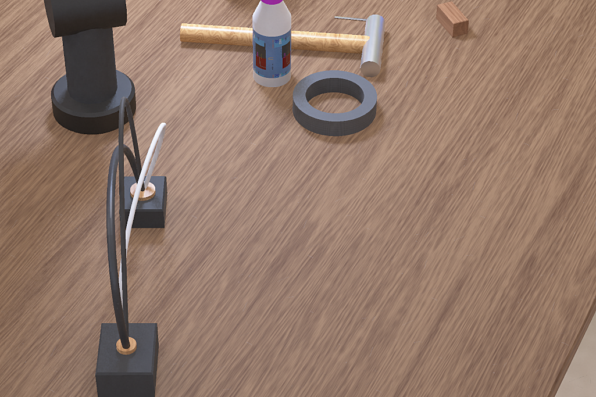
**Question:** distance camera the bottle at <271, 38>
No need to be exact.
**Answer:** 2 meters.

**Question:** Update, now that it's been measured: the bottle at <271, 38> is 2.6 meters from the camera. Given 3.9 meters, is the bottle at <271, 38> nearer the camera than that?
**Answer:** Yes.

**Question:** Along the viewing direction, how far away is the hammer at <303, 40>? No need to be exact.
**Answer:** 2.7 meters.

